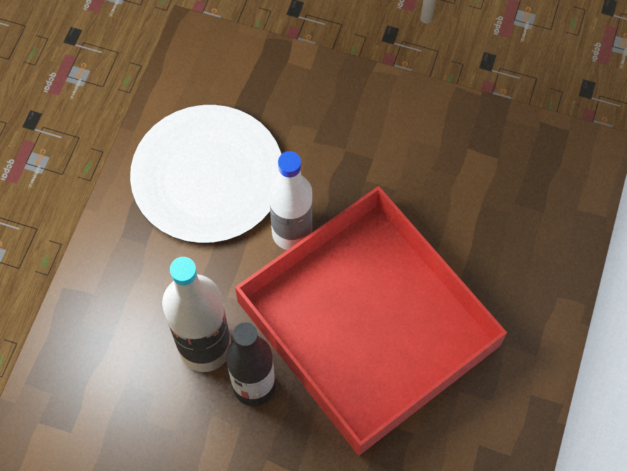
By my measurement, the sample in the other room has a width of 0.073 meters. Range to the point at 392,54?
Measured from the camera, the point at 392,54 is 2.6 meters away.
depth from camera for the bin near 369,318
In camera coordinates, the bin near 369,318 has a depth of 1.63 meters.
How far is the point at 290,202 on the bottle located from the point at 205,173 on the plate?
Between the point at 290,202 on the bottle and the point at 205,173 on the plate, the distance is 0.23 meters.
